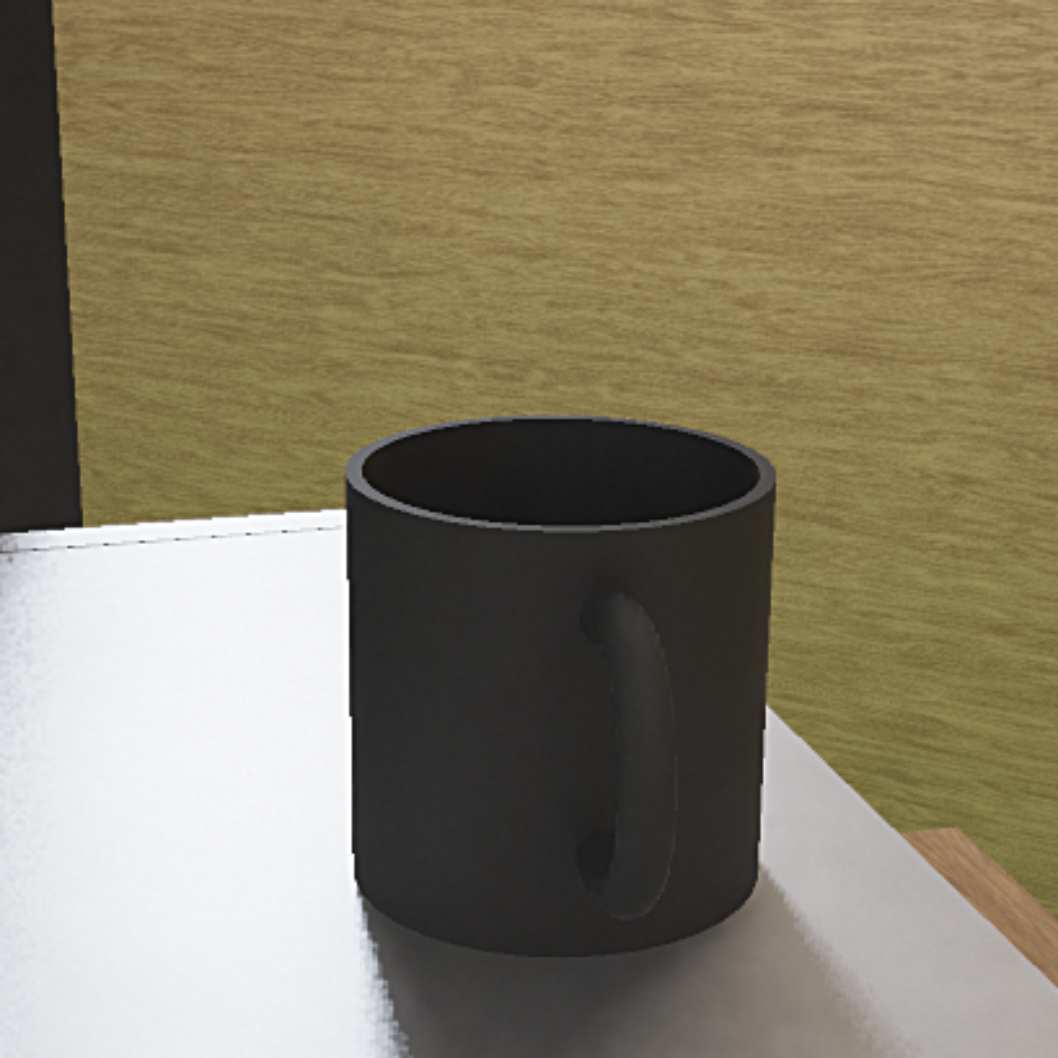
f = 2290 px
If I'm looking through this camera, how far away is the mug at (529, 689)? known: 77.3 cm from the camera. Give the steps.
Distance from the camera ≈ 77.3 cm (your figure)
No estimate is needed, so the answer is 77.3 cm.
